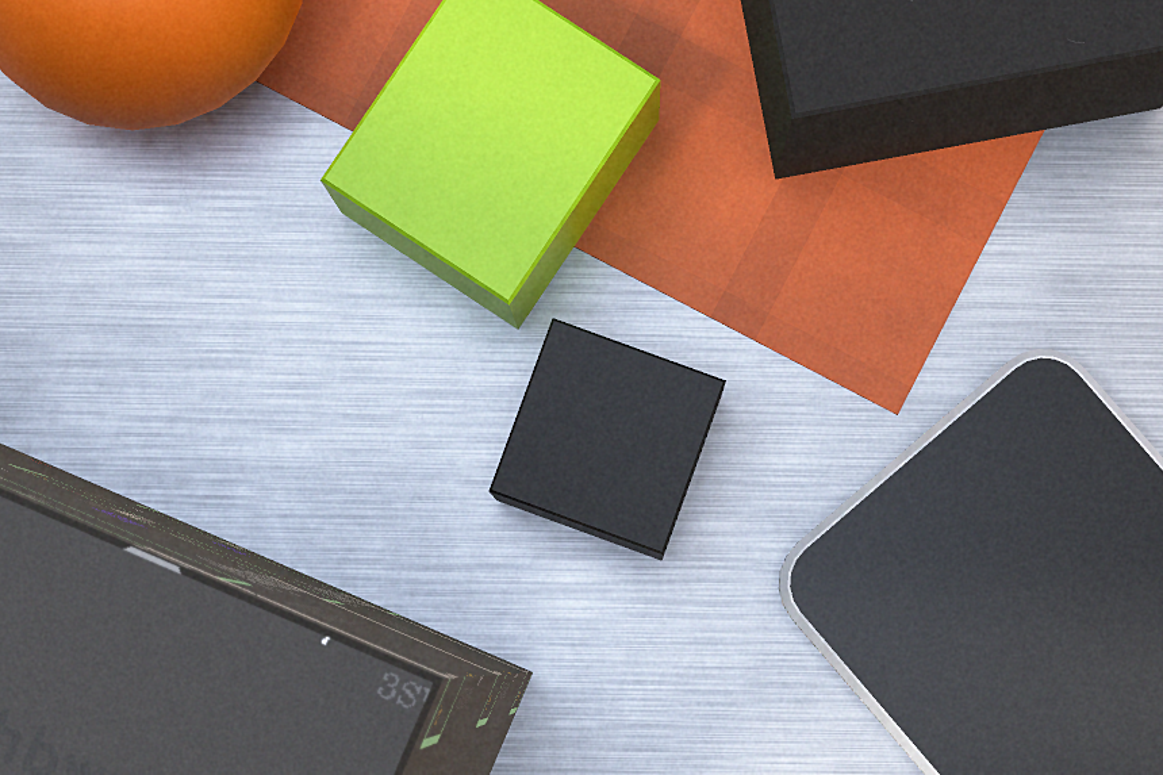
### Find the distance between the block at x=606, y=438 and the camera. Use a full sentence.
The scene depth at the block at x=606, y=438 is 59.5 centimeters.

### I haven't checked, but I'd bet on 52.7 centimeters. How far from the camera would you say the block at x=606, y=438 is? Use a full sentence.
The scene depth at the block at x=606, y=438 is 59.5 centimeters.

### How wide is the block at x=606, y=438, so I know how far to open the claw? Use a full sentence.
Edge to edge, the block at x=606, y=438 spans 3.5 centimeters.

